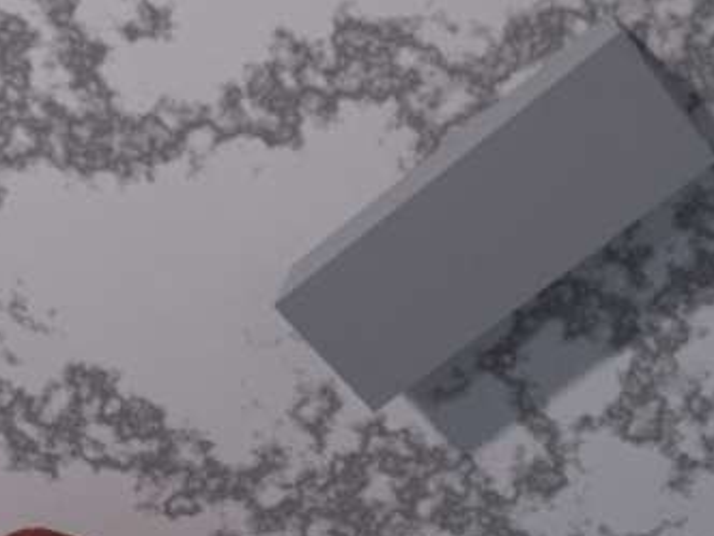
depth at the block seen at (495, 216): 9.9 inches
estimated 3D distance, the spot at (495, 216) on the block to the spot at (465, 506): 3.5 inches
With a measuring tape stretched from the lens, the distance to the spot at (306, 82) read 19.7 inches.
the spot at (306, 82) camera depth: 19.7 inches
